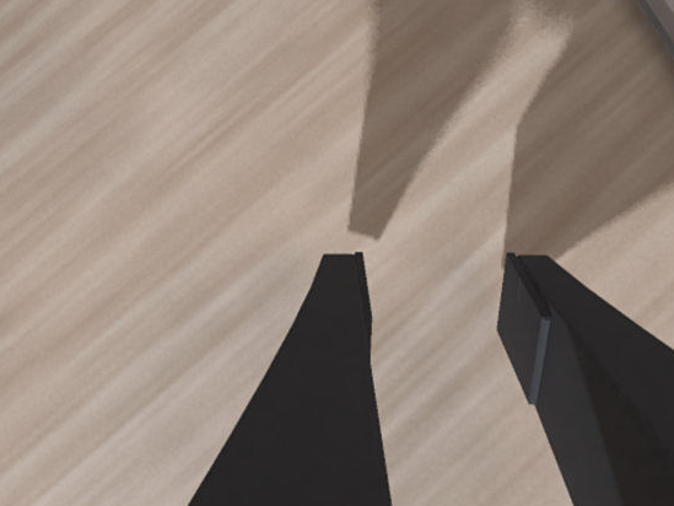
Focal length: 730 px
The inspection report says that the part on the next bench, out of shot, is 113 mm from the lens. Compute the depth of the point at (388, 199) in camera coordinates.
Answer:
approximately 157 mm
